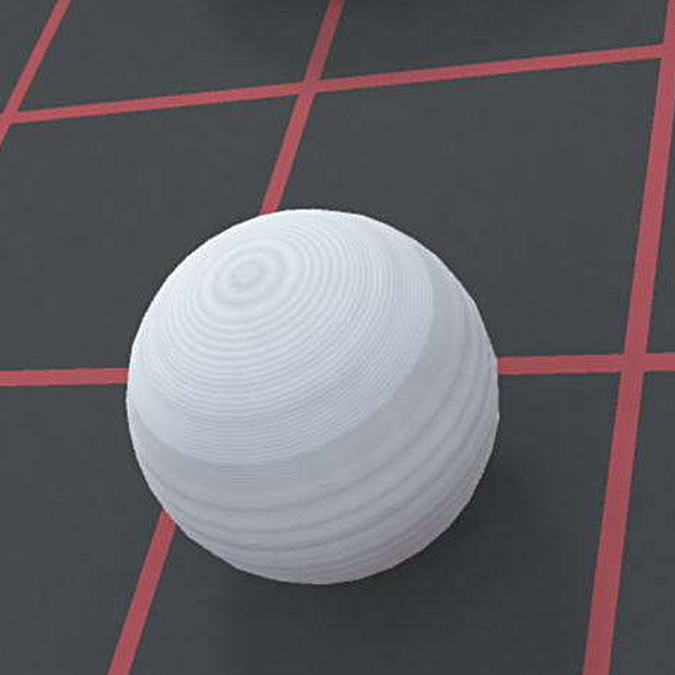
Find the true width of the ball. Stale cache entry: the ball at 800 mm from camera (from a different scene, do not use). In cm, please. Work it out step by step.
Distance ≈ 17.8 cm
Opposite edges: (126, 396), (496, 396)
Apparent size = 496 - 126 = 370 px
Focal length ≈ 1620 px
Actual size = distance × apparent size / focal length = 17.8 × 370 / 1620 = 4.1 cm
